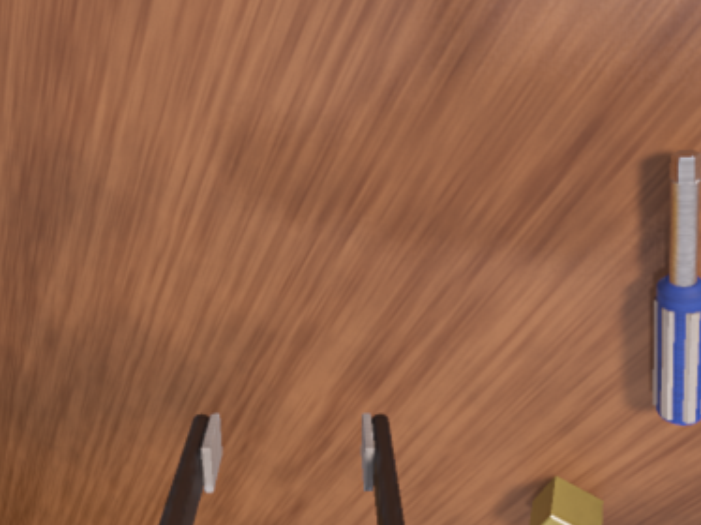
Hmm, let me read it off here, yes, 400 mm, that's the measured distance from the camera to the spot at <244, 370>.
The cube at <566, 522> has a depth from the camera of 327 mm.
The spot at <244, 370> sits 400 mm from the camera.
